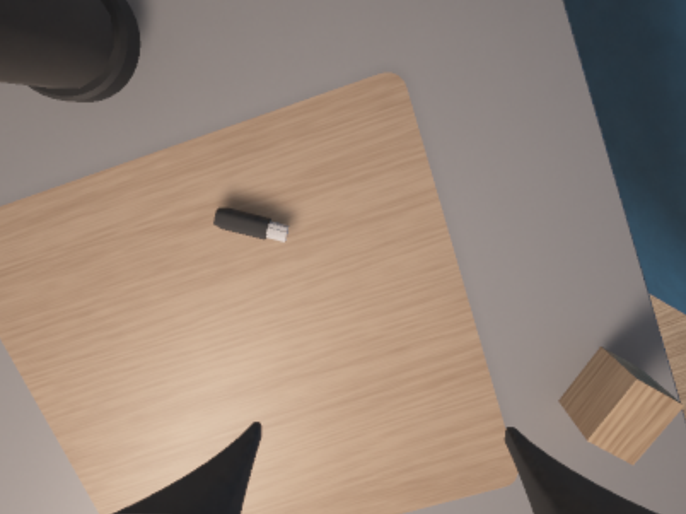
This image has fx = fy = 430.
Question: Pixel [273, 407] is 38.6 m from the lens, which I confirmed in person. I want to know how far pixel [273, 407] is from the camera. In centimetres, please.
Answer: Roughly 38.6 cm. The 38.6 m figure must have the wrong number or unit.

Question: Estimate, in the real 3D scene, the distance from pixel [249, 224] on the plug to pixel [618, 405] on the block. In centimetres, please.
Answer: 30.3 cm

